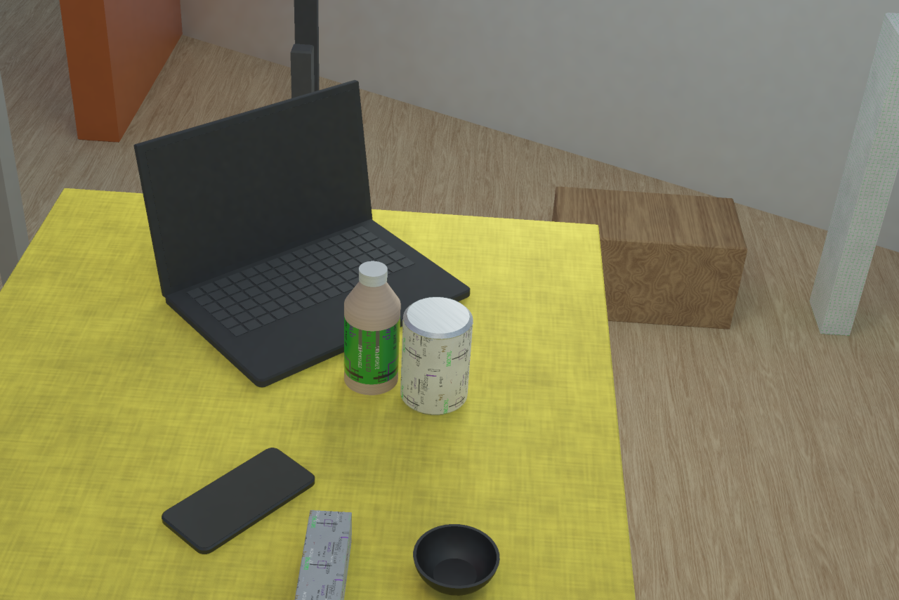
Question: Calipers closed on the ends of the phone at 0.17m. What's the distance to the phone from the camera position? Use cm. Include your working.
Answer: Actual size ≈ 17.0 cm (as stated)
Edge pixels: (179, 537), (295, 461)
Apparent size = √((295 − 179)² + (537 − 461)²) = 139 px
Focal length ≈ 1230 px
Distance = focal length × actual size / apparent size = 1230 × 17.0 / 139 = 150.4 cm
